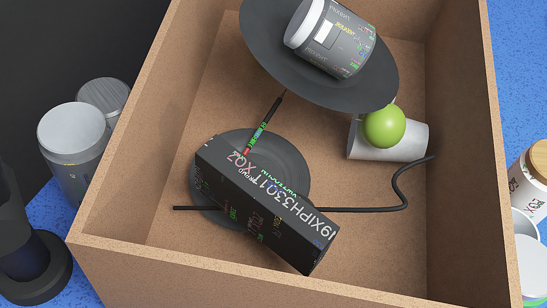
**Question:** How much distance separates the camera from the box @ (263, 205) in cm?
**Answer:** About 54.2cm.

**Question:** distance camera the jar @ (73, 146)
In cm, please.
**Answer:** About 57.8cm.

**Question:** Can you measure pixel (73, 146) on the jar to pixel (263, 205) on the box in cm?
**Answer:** About 23.3cm.

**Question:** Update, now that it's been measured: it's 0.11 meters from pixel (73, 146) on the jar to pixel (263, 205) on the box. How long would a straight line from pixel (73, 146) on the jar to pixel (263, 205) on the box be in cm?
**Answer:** 11cm.

